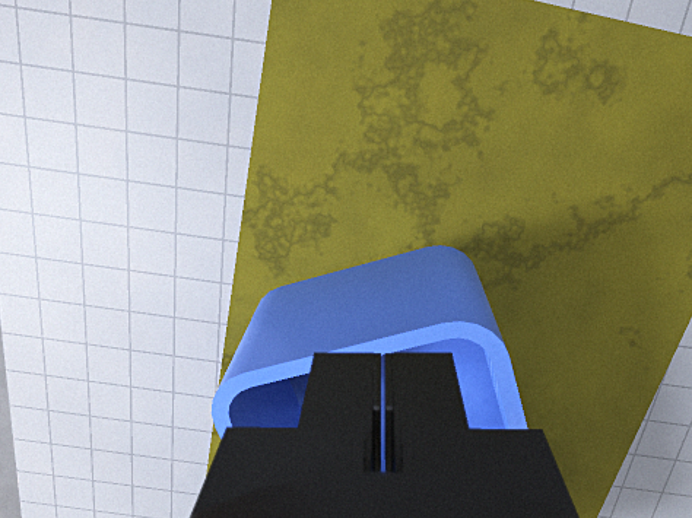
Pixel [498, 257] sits 0.24 m from the camera.
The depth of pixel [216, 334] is 0.265 m.
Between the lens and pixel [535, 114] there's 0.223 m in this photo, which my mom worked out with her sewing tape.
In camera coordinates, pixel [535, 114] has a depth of 0.223 m.
